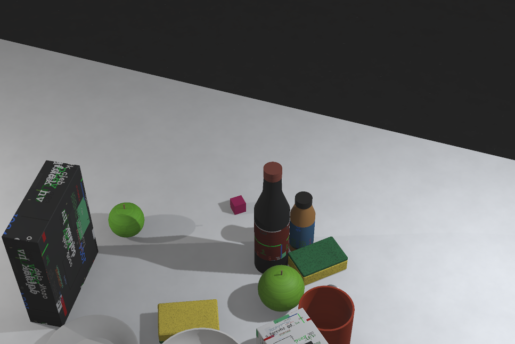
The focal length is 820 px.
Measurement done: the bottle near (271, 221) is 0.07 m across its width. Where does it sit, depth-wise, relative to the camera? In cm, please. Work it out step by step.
True span = 7.0 cm (from the question)
Opposite edges: (254, 217), (289, 217)
Span in pixels = 289 - 254 = 35 px
Depth = focal length · true span / span in pixels = 820 · 7.0 / 35 = 164.0 cm
